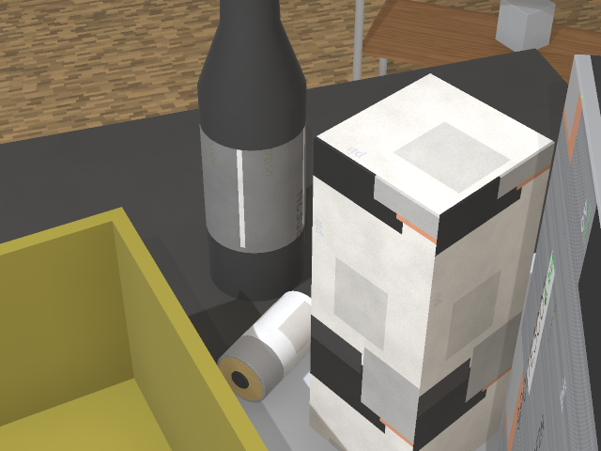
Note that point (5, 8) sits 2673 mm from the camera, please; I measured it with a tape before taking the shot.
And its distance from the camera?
2673 mm
